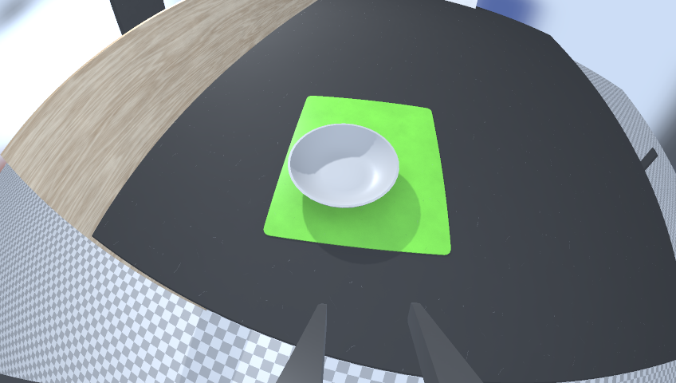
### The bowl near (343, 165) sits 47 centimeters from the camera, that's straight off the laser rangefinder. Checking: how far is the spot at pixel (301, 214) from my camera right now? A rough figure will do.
42 centimeters

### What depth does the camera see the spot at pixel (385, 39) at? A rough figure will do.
82 centimeters

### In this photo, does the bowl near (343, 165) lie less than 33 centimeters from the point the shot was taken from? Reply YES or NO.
NO

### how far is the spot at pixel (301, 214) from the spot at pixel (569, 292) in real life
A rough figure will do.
50 centimeters

